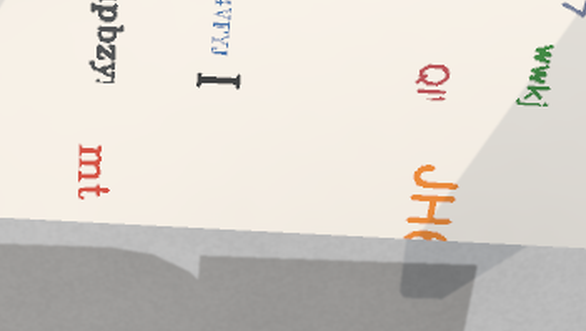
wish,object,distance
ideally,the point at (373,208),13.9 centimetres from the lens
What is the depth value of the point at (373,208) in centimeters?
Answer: Close to 12.7 centimetres.
